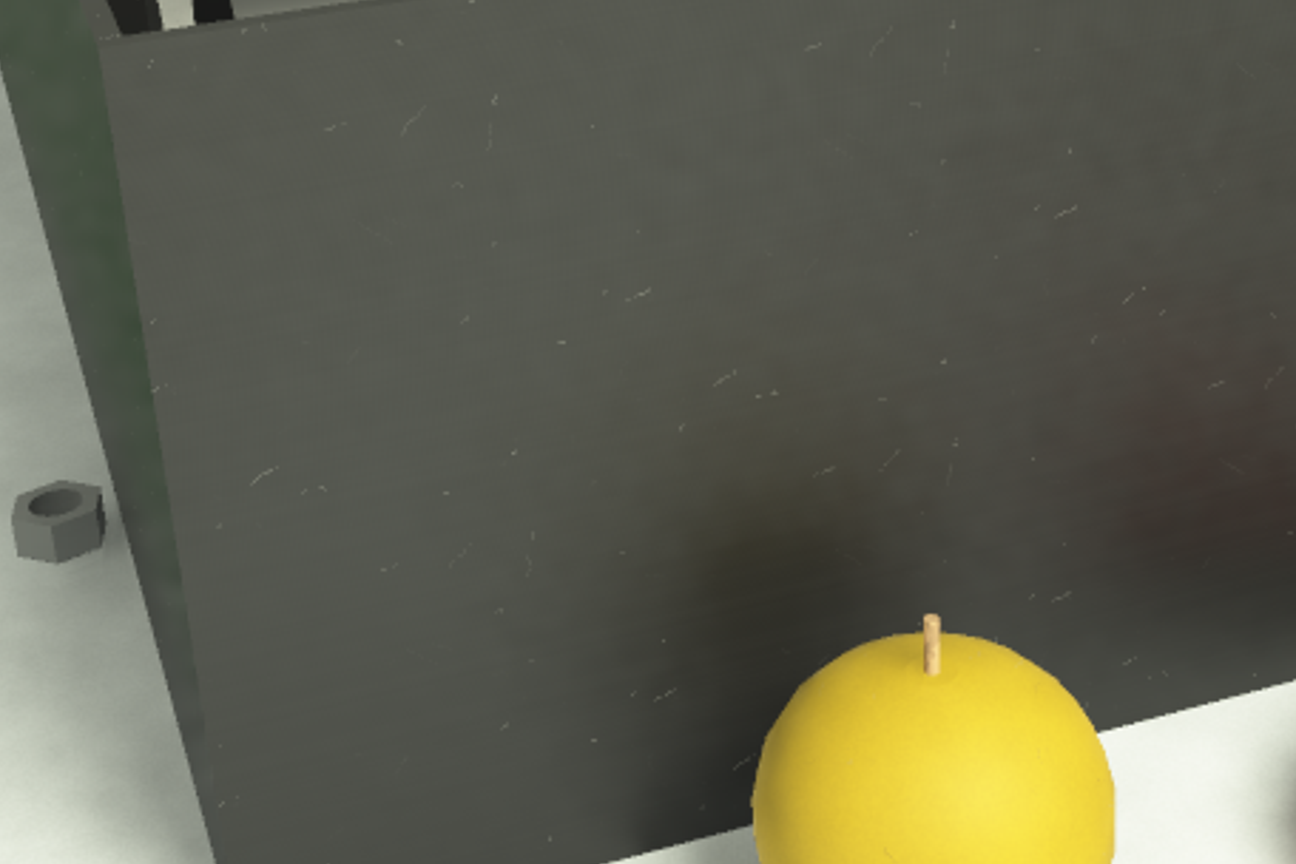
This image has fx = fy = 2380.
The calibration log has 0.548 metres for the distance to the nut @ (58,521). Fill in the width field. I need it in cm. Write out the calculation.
Depth = 54.8 cm (as stated)
Edges: (12, 522), (103, 522)
Apparent span = 103 − 12 = 91 px
Physical span = depth × apparent span / focal length = 54.8 × 91 / 2380 = 2.1 cm
